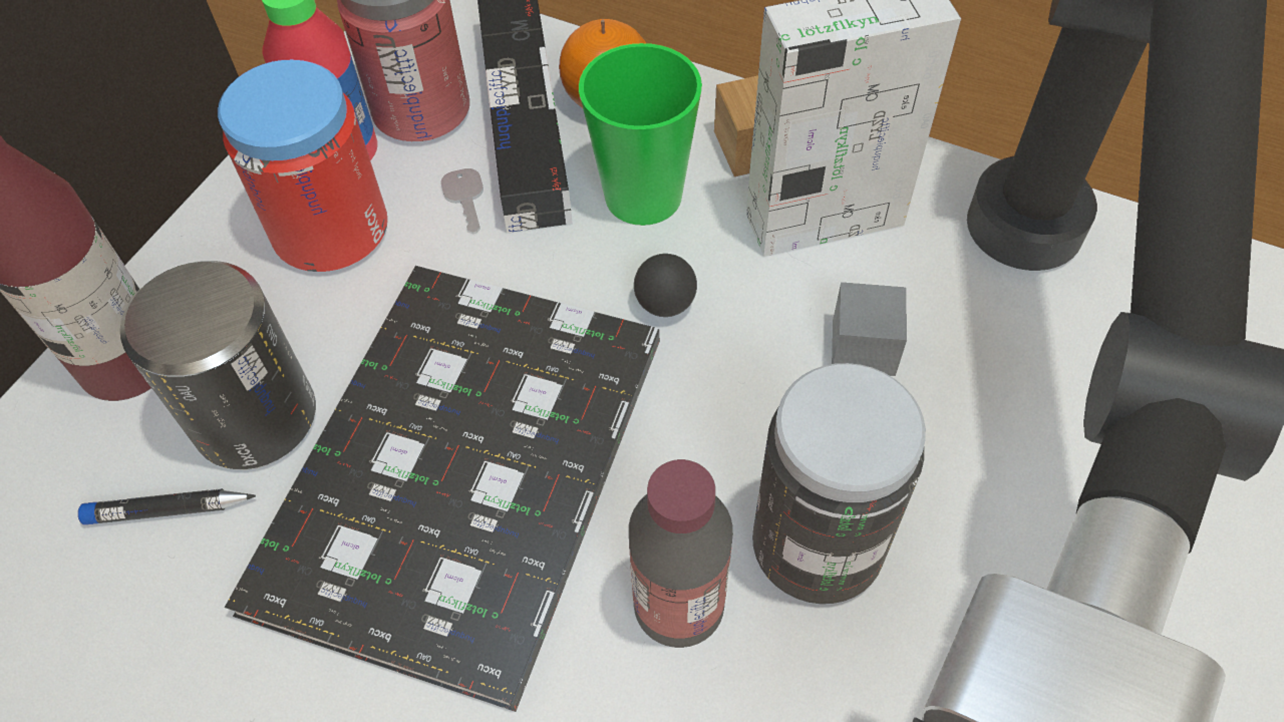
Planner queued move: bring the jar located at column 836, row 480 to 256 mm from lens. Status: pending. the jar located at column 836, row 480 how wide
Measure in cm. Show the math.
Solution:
Distance from the camera ≈ 50.7 cm
Opposite edges: (764, 455), (904, 511)
Size in pixels = √((904 − 764)² + (511 − 455)²) = 151 px
Focal length ≈ 1100 px
Real size = distance from the camera × size in pixels / focal length = 50.7 × 151 / 1100 = 7.0 cm
